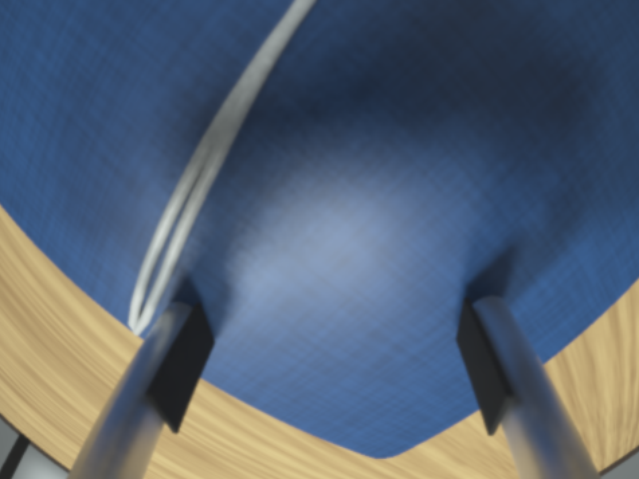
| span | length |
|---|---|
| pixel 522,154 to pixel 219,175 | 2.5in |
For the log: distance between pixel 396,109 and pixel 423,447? The vector from pixel 396,109 to pixel 423,447 has a length of 4.9in.
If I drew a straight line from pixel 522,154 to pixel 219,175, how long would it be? A straight line from pixel 522,154 to pixel 219,175 would be 2.5in long.
